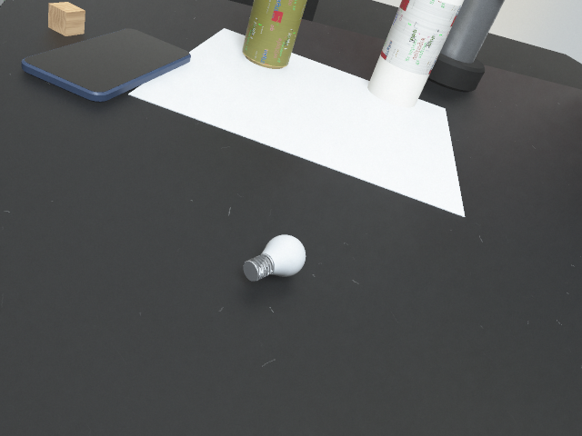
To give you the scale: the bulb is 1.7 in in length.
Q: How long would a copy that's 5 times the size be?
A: That comes to 8.5 in.
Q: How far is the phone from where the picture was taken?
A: 21.2 in from the camera.
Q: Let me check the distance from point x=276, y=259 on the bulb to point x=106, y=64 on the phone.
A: 13.1 in
